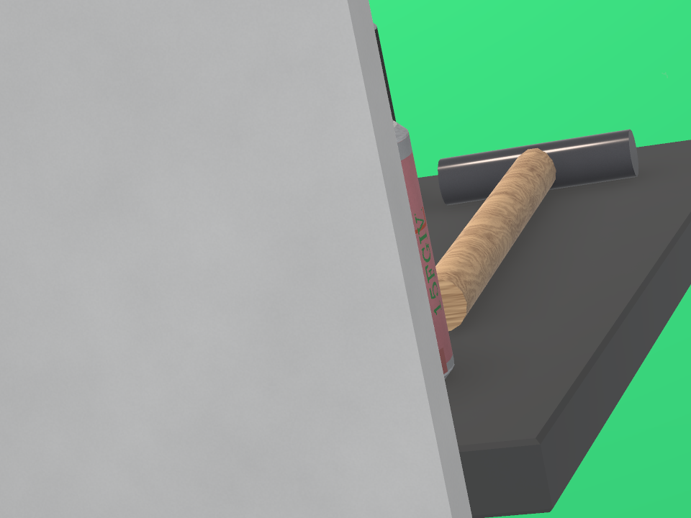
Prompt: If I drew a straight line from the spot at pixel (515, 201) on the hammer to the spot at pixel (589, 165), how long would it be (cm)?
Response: Around 11.4 centimeters

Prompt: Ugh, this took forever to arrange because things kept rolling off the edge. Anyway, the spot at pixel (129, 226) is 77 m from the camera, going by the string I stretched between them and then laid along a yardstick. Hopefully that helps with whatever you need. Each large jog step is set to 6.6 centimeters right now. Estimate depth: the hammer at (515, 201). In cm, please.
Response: Around 123.5 centimeters

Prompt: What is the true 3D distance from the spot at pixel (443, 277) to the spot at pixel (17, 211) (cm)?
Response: Around 34.2 centimeters

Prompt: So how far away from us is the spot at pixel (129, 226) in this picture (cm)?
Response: I think there's been a mix-up: it looks like 76.8 centimeters, not 77 m.

